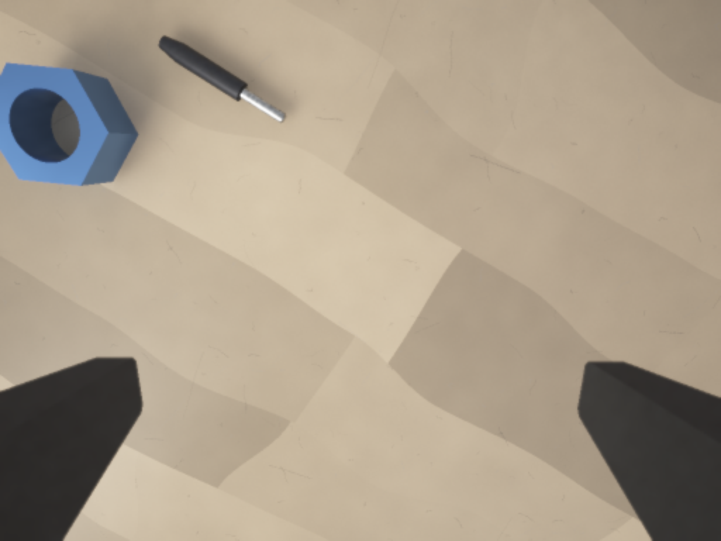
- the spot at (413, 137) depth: 16.8 centimetres
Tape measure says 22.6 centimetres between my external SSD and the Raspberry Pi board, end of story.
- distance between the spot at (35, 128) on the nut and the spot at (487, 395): 21.1 centimetres
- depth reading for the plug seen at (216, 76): 15.7 centimetres
